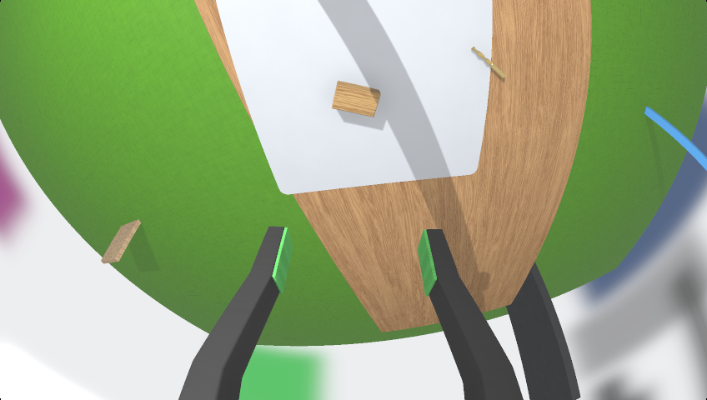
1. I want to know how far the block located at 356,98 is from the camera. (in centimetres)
33 cm
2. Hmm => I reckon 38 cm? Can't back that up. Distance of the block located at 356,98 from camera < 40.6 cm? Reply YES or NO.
YES
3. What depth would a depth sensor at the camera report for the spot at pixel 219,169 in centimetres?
153.4 cm
